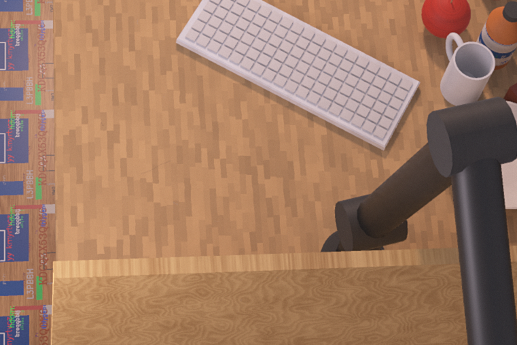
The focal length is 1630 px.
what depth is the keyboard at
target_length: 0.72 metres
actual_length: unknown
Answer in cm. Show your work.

True size: about 35.6 cm
Edges: (196, 9), (401, 116)
Size in the image = sqrt((401 - 196)^2 + (116 - 9)^2) = 231 px
Distance from the camera = focal length * true size / size in the image = 1630 * 35.6 / 231 = 251.2 cm
